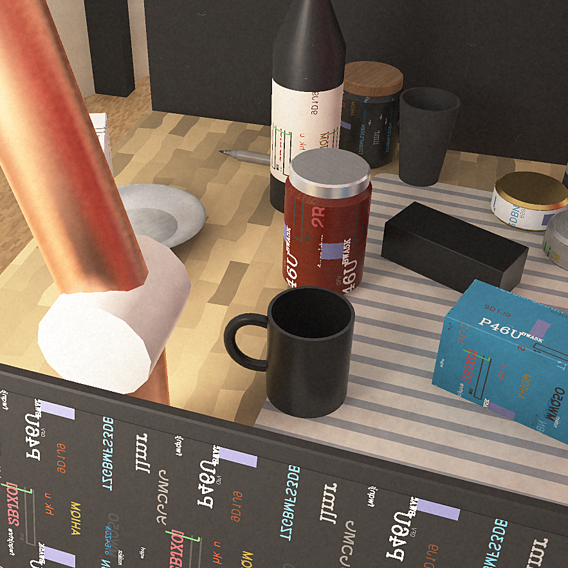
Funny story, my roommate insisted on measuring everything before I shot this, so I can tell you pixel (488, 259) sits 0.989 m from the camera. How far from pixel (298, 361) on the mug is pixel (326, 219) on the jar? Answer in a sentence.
I get 0.209 m.
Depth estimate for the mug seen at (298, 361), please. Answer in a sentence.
That's 0.793 m.
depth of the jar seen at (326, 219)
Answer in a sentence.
The camera is 0.93 m from the jar seen at (326, 219).
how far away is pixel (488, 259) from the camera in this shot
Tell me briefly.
0.989 m, as you mentioned.
